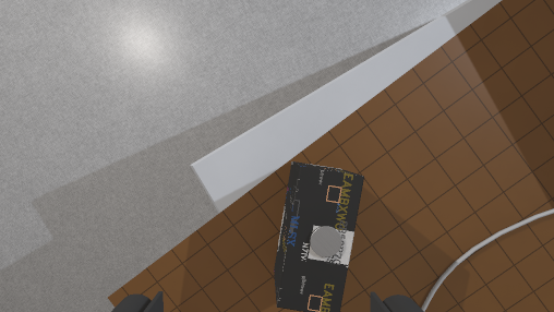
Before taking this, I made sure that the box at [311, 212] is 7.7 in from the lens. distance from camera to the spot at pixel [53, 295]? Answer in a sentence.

It's 34 in away.

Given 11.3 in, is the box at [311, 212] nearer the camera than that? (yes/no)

Yes

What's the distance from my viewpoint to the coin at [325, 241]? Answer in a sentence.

It's 7.7 in away.

